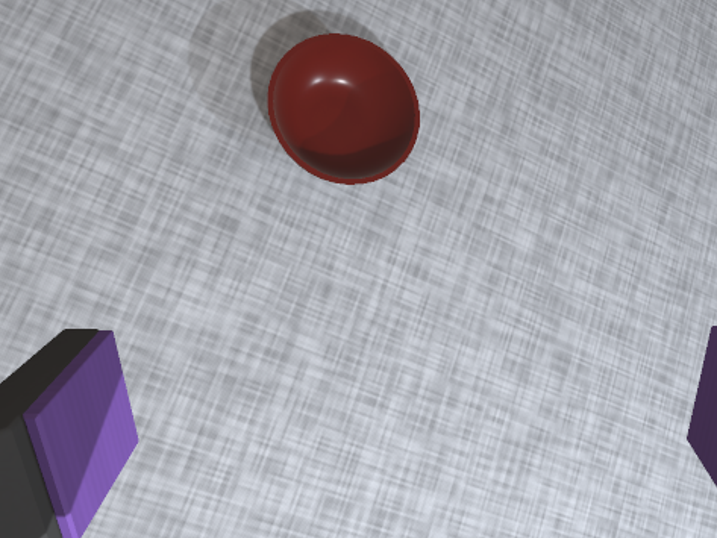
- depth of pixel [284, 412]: 32.9 centimeters
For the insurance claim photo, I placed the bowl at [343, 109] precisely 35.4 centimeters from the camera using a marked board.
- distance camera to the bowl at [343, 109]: 35.4 centimeters
